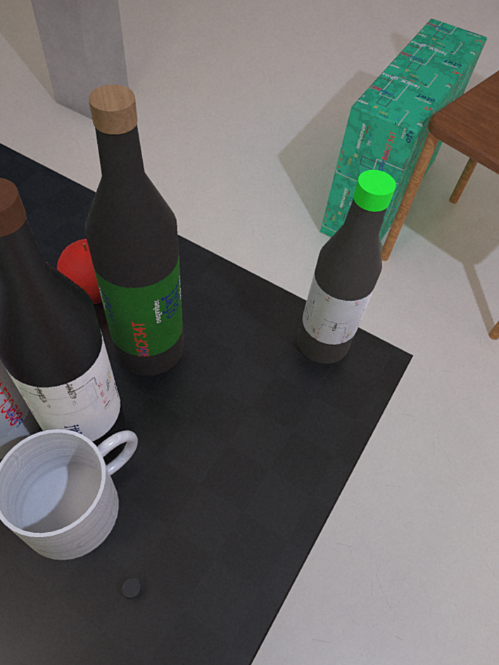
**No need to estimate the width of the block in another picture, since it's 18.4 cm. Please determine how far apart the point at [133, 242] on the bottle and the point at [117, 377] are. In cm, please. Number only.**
20.2

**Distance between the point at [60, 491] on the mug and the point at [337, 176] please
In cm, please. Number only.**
120.7

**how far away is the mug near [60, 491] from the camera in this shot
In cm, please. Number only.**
49.9

